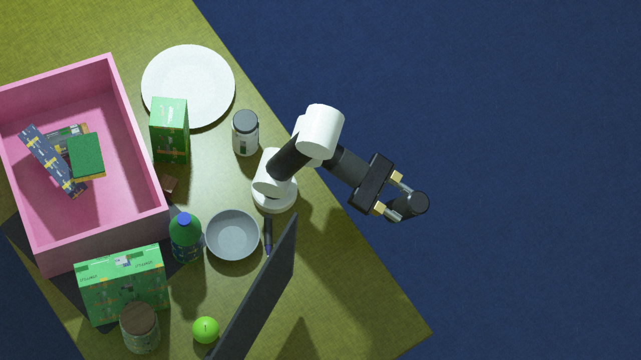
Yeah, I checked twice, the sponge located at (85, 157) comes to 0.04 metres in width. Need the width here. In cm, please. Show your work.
Real span = 4.0 cm, as given
Answer: 4.0 cm
